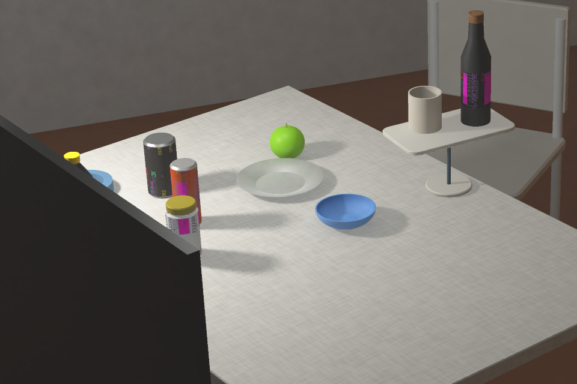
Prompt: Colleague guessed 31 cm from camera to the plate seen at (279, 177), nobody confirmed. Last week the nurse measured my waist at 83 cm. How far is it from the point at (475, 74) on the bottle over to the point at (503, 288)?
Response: 48 cm

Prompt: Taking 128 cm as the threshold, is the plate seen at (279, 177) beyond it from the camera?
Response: yes

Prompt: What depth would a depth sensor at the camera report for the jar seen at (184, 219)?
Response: 294 cm

